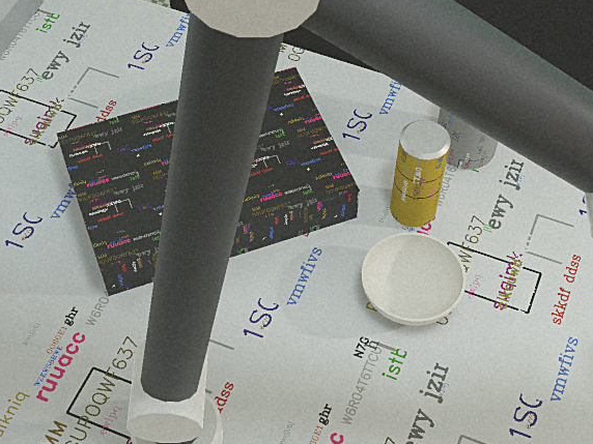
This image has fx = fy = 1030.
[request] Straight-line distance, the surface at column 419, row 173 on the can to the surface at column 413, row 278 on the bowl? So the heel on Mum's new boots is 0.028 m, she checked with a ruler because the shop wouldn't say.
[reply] approx. 0.122 m
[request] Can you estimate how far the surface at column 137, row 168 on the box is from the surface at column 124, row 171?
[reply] approx. 0.014 m
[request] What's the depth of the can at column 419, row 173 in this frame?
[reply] approx. 1.08 m
